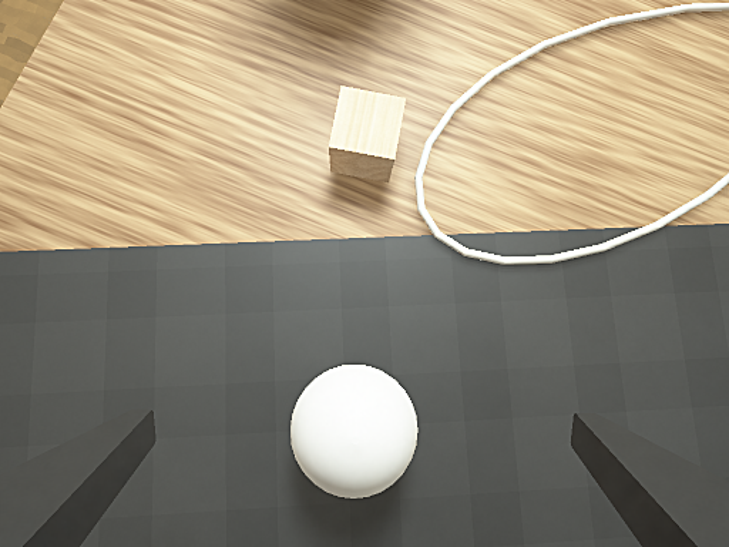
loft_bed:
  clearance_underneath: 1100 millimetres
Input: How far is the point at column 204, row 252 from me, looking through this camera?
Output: 206 millimetres
